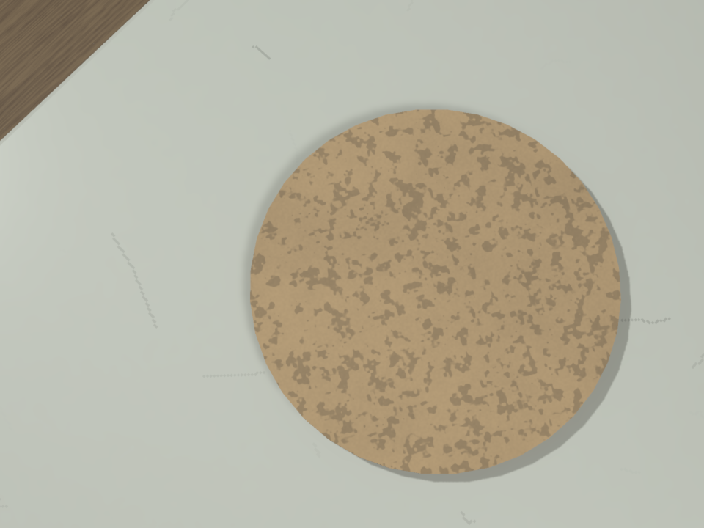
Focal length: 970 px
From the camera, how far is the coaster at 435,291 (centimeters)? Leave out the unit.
24.5
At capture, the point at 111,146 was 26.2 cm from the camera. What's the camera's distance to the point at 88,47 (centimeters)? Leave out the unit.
126.2
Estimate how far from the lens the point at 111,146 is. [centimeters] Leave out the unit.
26.2
